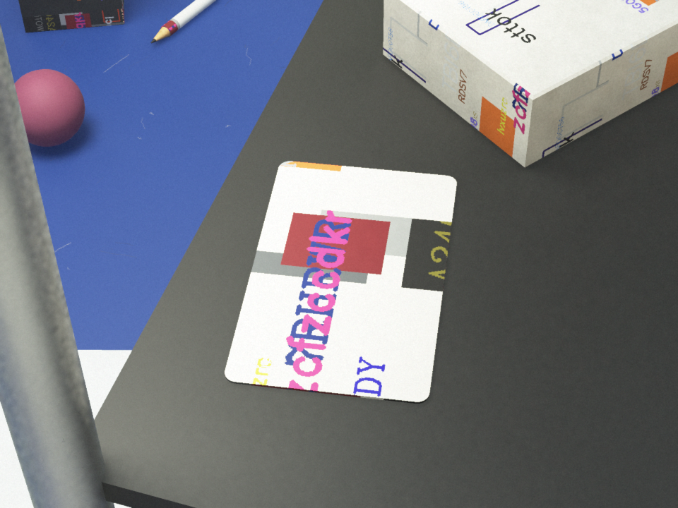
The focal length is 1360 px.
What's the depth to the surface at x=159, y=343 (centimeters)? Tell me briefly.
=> Estimated at 36.4 centimetres.
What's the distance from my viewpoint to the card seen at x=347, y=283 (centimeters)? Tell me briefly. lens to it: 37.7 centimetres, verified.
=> No need to estimate: it's 37.7 centimetres.
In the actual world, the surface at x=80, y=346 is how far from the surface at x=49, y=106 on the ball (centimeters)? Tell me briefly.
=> Straight line: 13.7 centimetres.
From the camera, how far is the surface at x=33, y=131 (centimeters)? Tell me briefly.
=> The camera is 68.5 centimetres from the surface at x=33, y=131.
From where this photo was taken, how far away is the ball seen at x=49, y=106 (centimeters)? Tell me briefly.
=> The depth is 68.1 centimetres.
